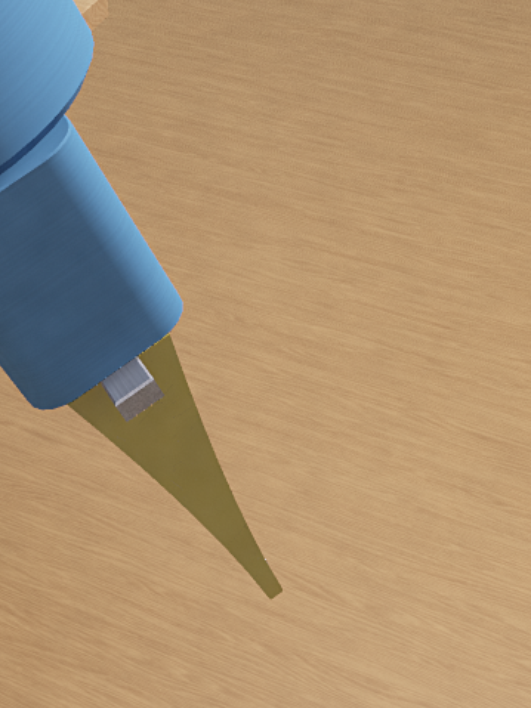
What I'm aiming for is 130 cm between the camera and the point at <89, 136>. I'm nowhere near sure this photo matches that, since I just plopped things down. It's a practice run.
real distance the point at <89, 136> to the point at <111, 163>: 10.4 cm
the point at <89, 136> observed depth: 224.8 cm
